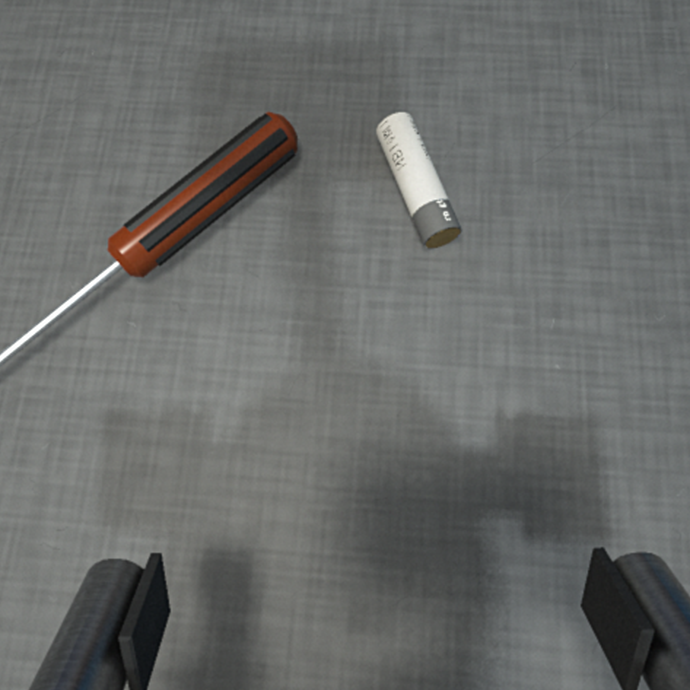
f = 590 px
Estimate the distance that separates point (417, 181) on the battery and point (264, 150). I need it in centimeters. 5.6
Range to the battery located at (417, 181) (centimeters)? 20.9
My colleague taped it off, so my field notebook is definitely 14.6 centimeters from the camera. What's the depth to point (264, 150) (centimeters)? 21.1
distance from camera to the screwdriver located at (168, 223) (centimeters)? 20.3
